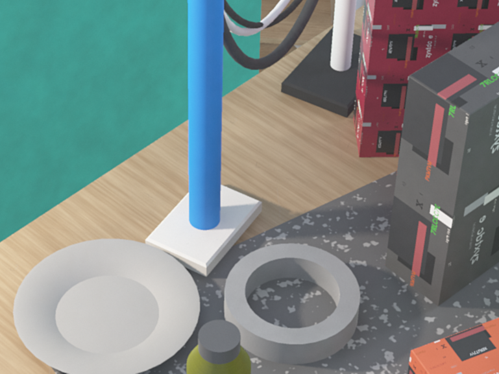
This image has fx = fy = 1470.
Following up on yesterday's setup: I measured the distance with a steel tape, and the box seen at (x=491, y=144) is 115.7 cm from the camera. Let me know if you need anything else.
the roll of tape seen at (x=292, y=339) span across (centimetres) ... 11.1
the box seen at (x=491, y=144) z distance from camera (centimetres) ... 115.7
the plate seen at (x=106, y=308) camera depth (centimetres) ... 123.7
